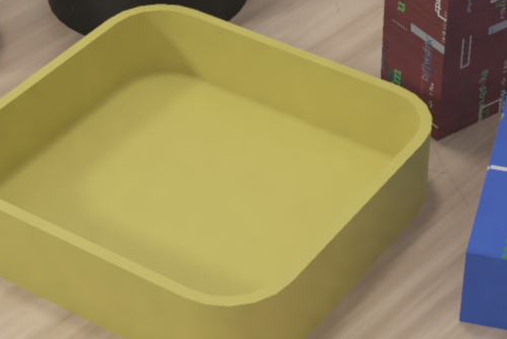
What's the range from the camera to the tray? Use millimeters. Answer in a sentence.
The tray has a depth from the camera of 460 mm.
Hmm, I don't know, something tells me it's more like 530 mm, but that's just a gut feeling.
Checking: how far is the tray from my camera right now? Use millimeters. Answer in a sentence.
The tray is at a depth of 460 mm.
